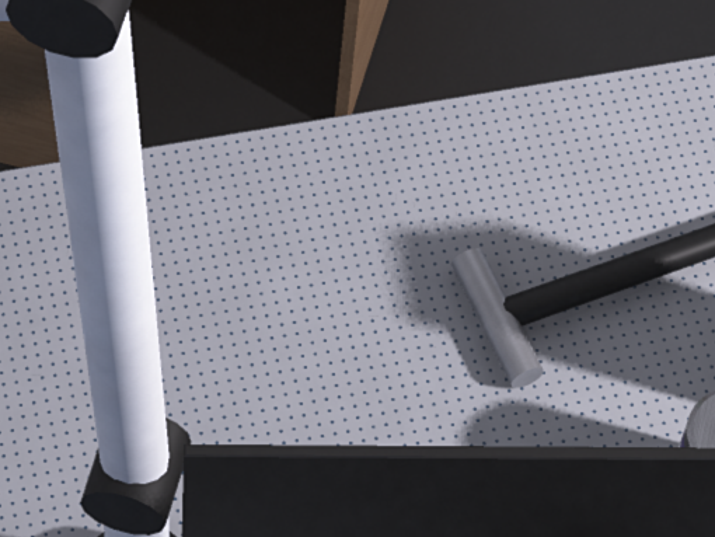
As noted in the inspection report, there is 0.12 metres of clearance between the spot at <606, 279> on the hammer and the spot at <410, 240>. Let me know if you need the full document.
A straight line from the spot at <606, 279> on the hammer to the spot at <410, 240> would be 0.12 metres long.
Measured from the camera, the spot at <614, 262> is 1.79 metres away.
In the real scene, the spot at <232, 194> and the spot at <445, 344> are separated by 0.16 metres, point to point.
